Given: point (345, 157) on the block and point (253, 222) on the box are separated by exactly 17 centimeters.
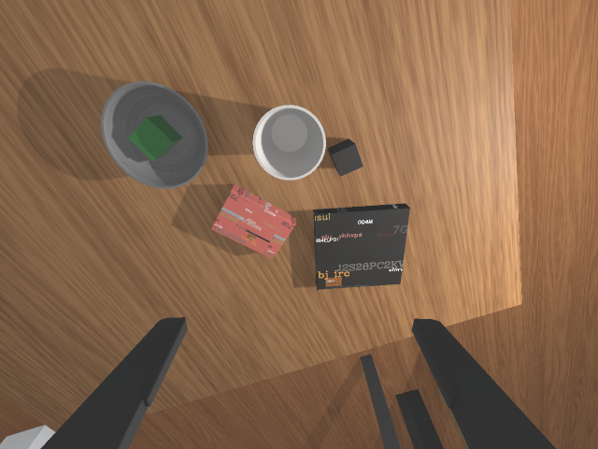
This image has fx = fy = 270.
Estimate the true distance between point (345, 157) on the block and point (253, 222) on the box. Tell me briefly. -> I get 17 centimeters.
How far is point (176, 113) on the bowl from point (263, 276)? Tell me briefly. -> 30.2 centimeters
